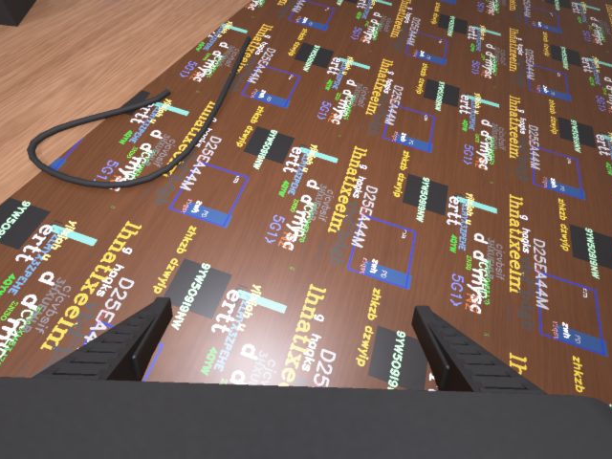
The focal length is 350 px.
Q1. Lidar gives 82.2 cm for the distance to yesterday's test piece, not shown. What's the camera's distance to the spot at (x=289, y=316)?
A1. About 25.5 cm

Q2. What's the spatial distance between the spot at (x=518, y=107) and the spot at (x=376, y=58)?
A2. About 17.3 cm

